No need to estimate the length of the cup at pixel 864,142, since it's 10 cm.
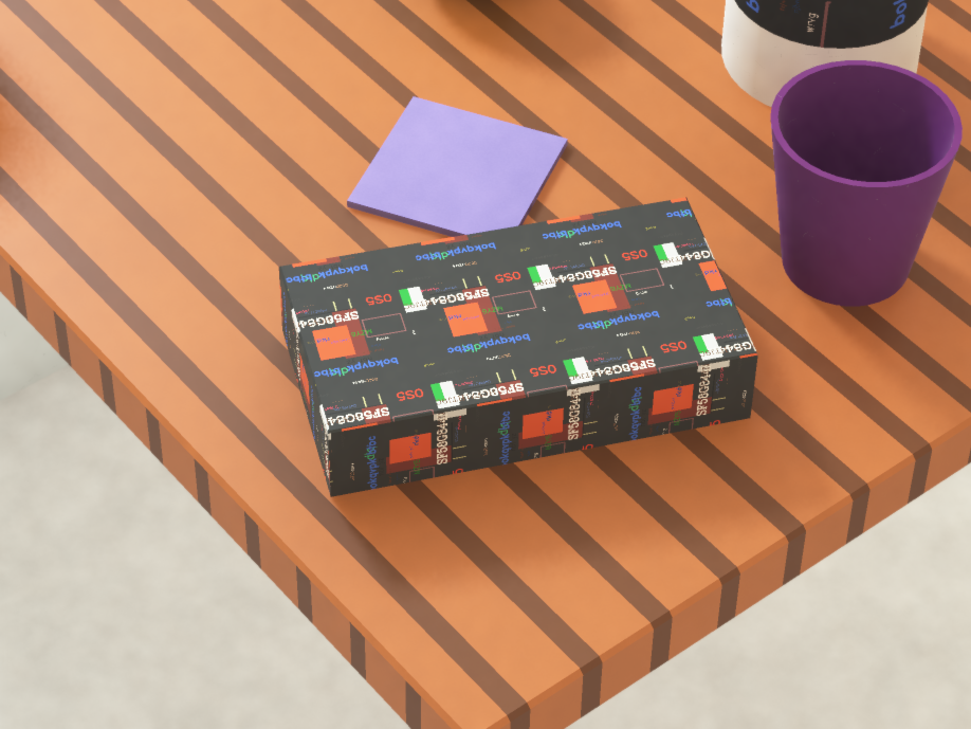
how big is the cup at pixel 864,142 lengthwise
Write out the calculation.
Physical size = 10.0 cm (as stated)
No estimate is needed, so the answer is 10.0 cm.
